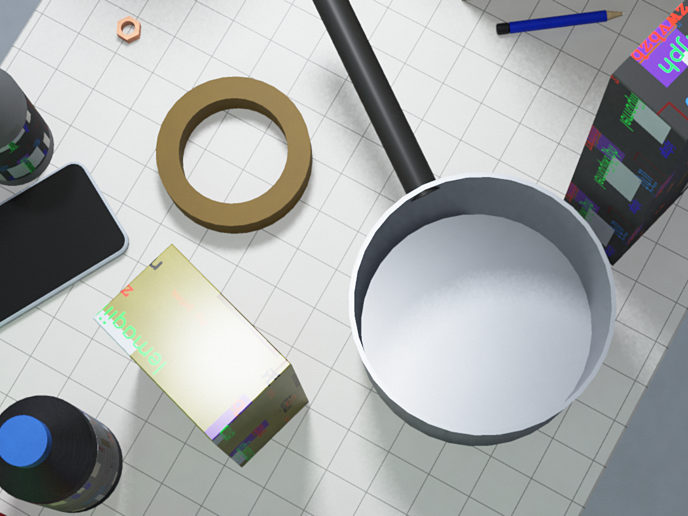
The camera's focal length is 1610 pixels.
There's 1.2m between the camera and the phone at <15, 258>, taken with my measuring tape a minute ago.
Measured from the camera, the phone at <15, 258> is 1.2m away.
